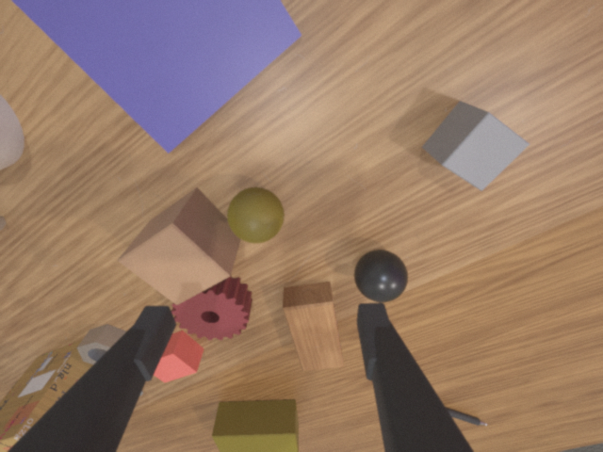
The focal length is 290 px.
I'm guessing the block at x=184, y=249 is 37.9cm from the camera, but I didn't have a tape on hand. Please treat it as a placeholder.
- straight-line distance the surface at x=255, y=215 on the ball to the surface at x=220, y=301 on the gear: 8cm.
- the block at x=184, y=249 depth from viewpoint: 14.2cm.
